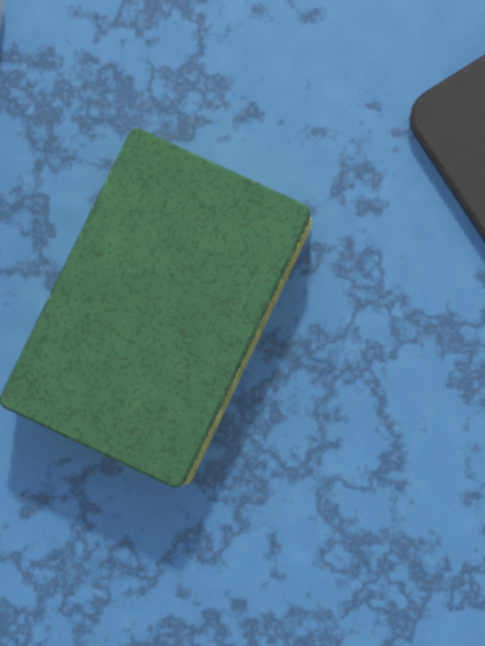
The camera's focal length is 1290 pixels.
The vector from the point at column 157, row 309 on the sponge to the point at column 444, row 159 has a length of 11.8 cm.
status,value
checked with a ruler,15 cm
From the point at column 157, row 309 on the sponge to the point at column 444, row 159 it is 15 cm.
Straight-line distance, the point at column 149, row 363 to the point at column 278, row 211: 8.8 cm.
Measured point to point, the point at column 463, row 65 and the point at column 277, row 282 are 14.3 cm apart.
